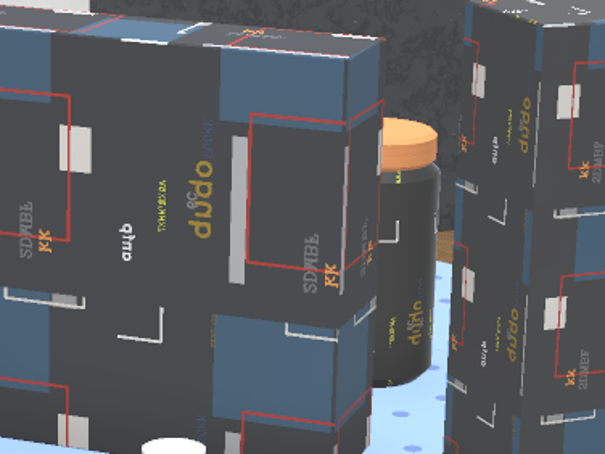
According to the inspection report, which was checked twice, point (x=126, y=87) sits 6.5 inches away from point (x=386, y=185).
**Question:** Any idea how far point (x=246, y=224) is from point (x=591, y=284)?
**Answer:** About 6 inches.

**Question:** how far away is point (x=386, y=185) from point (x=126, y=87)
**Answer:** 6.5 inches.

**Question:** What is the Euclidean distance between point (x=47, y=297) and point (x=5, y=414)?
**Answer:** About 2.4 inches.

